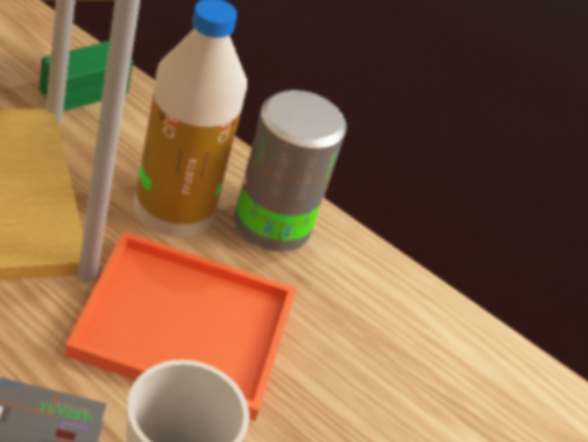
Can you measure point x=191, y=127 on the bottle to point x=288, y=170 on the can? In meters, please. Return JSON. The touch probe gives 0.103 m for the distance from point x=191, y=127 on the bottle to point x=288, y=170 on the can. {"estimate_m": 0.103}
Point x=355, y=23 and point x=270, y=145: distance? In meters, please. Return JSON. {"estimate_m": 0.538}
